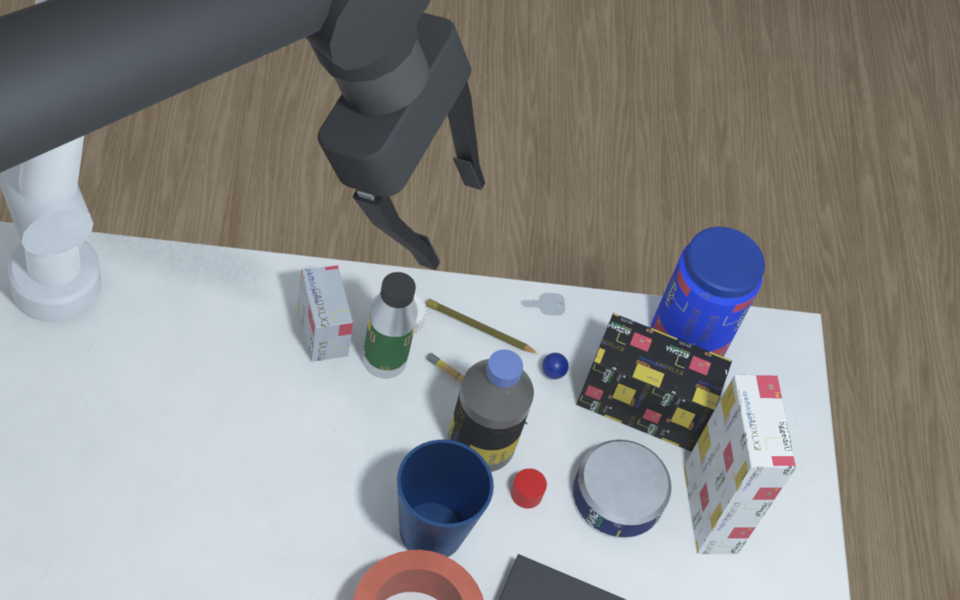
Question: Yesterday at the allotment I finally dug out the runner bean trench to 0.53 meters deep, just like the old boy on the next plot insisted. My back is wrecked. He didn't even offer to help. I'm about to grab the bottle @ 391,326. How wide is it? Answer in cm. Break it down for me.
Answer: Distance from the camera ≈ 142.5 cm
Edge pixels: (368, 320), (413, 329)
Size in the image = √((413 − 368)² + (329 − 320)²) = 46 px
Focal length ≈ 1600 px
Physical size = distance from the camera × size in the image ÷ focal length = 142.5 × 46 ÷ 1600 = 4.1 cm
